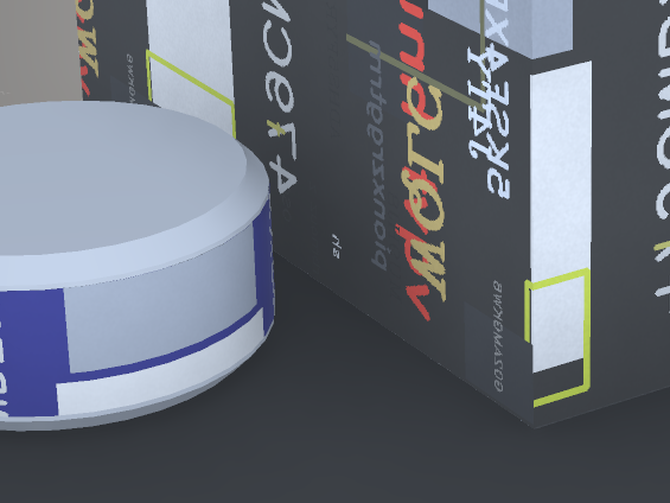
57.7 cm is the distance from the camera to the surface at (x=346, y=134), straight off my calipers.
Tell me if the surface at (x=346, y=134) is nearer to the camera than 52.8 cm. No
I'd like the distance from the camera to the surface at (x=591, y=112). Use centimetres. Around 51.7 cm
